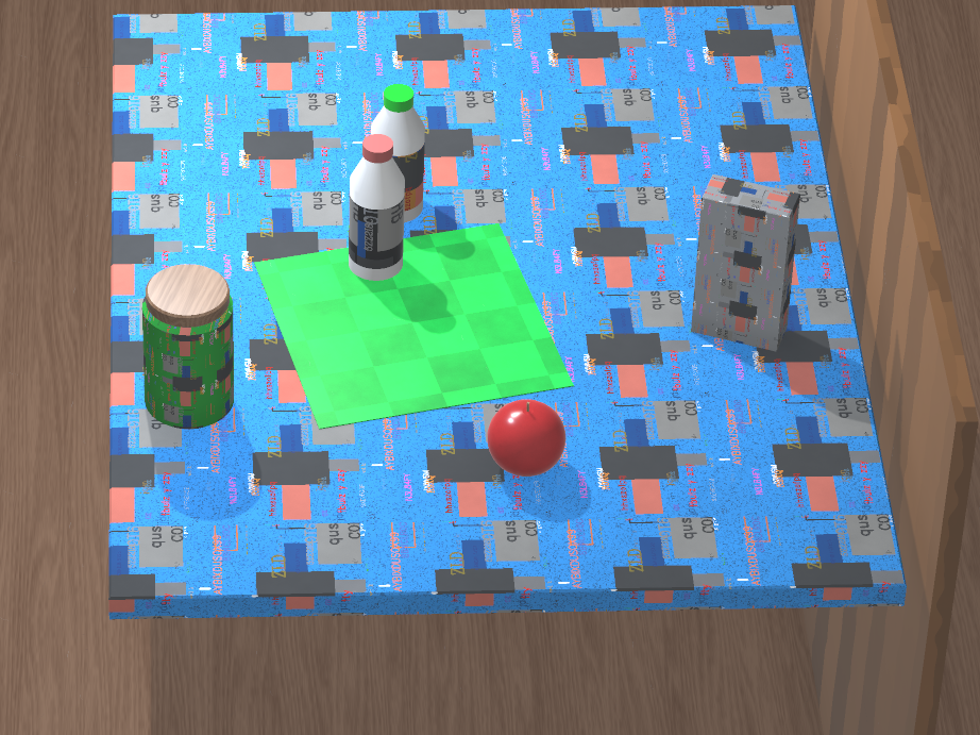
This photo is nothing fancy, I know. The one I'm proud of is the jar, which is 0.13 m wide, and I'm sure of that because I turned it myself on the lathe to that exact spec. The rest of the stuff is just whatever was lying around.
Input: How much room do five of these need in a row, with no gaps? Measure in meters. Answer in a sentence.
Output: It works out to 0.65 m.
